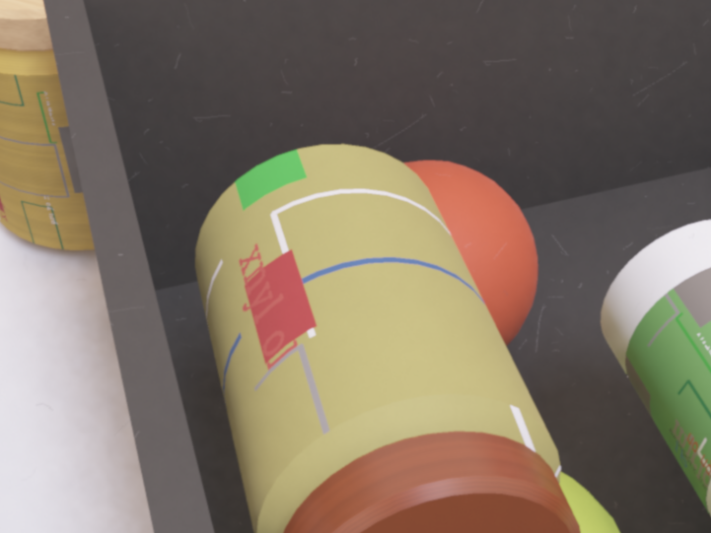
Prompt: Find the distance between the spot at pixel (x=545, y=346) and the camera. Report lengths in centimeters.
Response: 41.4 centimetres

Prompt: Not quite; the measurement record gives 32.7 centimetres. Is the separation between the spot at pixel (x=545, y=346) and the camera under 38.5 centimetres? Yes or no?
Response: yes

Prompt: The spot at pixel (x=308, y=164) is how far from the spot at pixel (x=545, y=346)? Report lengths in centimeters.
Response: 12.1 centimetres

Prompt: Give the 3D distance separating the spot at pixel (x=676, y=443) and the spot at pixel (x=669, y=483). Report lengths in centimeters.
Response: 7.2 centimetres

